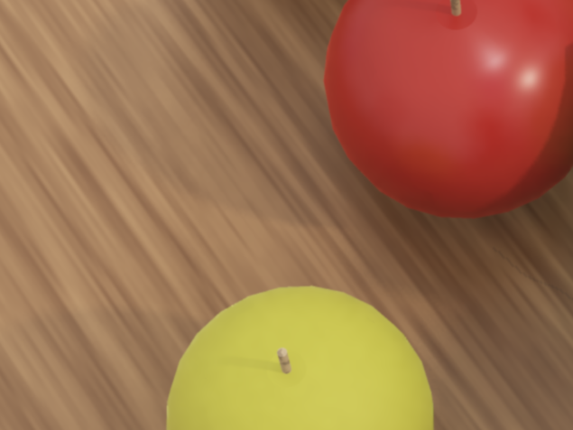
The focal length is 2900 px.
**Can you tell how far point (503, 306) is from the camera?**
0.801 meters

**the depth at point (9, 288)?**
0.82 meters

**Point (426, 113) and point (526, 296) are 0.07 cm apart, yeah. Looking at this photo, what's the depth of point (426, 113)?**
0.76 meters

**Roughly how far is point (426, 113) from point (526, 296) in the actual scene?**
I think there's been a mix-up: it looks like 0.07 meters, not 0.07 cm.

